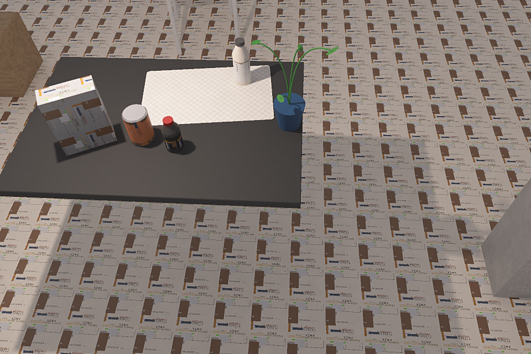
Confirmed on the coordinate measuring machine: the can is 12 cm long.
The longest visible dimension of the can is 12 cm.
